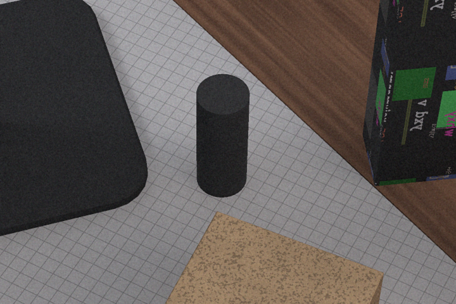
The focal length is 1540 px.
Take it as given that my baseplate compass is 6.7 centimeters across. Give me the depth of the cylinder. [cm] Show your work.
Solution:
Actual span ≈ 2.8 cm
Endpoints: (196, 135), (247, 135)
Apparent span = 247 - 196 = 51 px
Depth = focal length × actual span / apparent span = 1540 × 2.8 / 51 = 84.5 cm
